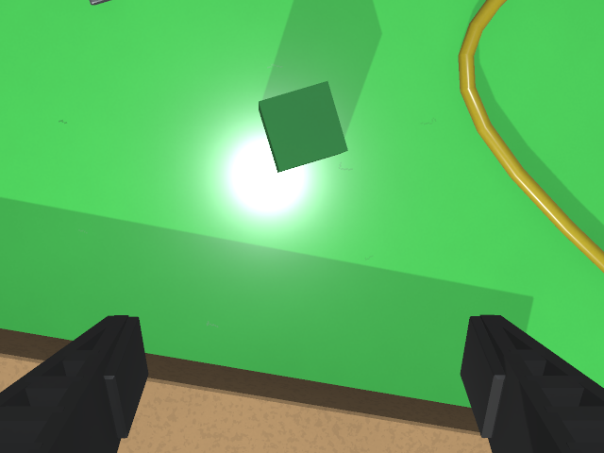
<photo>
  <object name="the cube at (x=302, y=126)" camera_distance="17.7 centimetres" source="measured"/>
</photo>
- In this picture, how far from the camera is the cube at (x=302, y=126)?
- The camera is 17.7 centimetres from the cube at (x=302, y=126).
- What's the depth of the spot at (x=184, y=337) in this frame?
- That's 20.1 centimetres.
